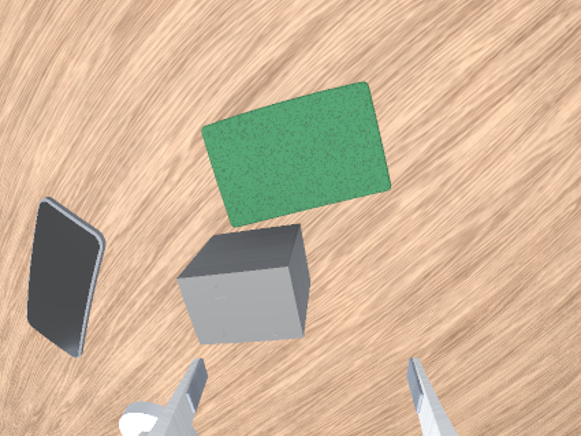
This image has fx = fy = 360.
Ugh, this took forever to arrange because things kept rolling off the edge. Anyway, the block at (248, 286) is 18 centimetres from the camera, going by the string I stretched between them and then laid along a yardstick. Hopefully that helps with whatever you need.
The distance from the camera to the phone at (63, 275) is 26.6 centimetres.
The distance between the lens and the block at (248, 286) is 18 centimetres.
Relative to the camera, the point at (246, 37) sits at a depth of 20.4 centimetres.
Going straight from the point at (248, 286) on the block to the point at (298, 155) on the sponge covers 7.5 centimetres.
